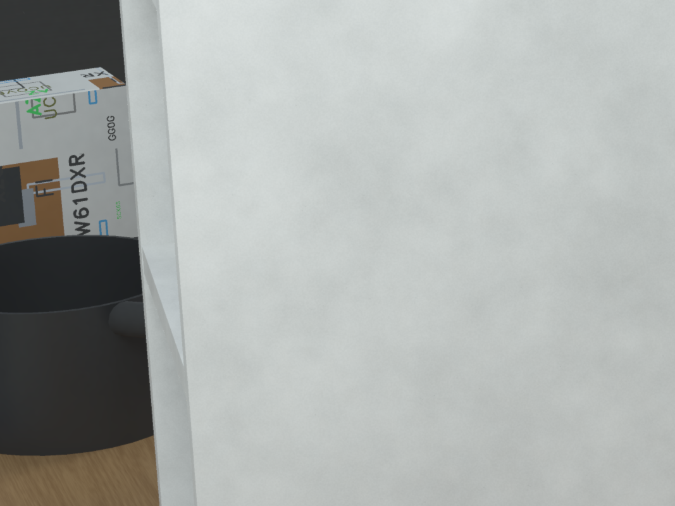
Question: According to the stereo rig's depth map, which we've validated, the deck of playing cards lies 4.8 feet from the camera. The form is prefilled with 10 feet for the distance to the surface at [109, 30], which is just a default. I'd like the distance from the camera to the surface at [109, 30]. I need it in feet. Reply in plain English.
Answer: Maybe 8.5 feet.

